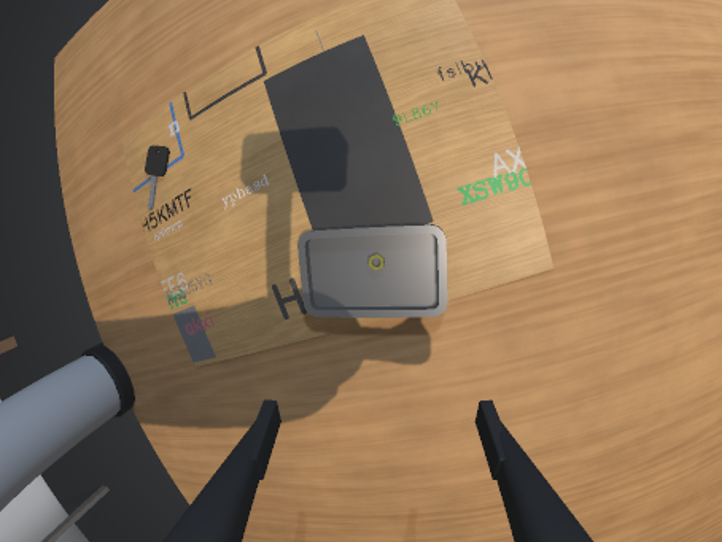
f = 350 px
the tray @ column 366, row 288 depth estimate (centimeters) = 24.4
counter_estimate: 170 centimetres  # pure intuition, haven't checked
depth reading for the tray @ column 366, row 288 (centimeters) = 24.4
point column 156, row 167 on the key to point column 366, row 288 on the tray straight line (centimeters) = 21.2
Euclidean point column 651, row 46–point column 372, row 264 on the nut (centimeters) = 27.8
